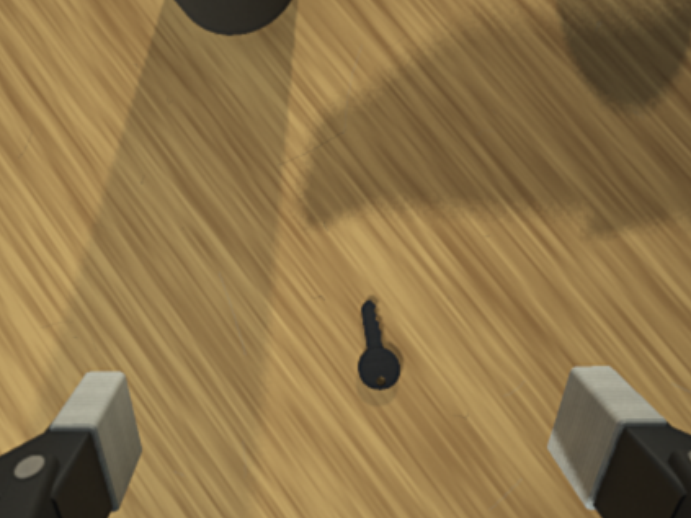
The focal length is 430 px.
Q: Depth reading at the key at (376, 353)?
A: Roughly 19 cm.
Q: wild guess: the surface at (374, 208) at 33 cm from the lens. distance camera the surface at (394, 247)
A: Roughly 20 cm.
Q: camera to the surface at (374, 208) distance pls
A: Roughly 20 cm.
